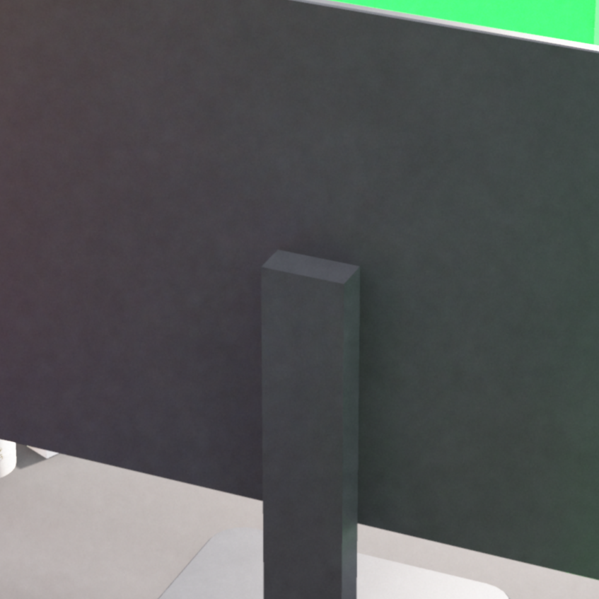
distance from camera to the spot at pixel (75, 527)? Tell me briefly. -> Roughly 2.16 m.
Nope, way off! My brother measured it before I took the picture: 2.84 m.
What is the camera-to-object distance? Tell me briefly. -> 2.84 m.
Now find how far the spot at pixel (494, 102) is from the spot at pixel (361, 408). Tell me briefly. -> I get 0.32 m.
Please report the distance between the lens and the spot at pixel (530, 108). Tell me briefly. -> 2.37 m.
